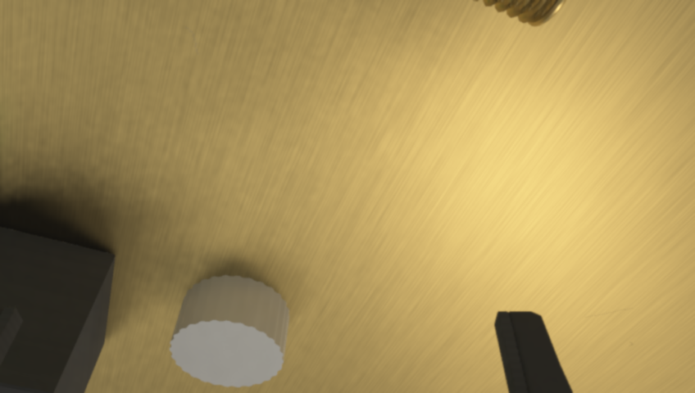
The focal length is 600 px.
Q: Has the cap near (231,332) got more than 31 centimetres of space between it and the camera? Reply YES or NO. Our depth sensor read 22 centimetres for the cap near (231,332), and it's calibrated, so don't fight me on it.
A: NO
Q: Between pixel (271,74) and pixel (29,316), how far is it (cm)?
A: 11 centimetres
